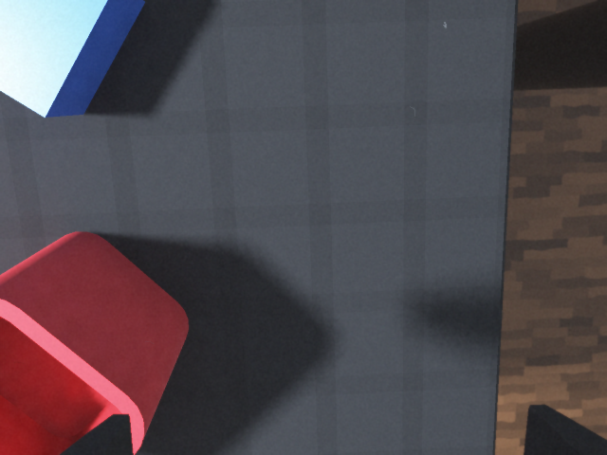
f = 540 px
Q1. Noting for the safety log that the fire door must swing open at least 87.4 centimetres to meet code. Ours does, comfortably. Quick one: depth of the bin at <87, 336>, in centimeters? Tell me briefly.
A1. About 17.6 centimetres from the camera.

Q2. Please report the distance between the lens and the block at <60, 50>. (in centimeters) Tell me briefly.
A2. About 18.4 centimetres from the camera.

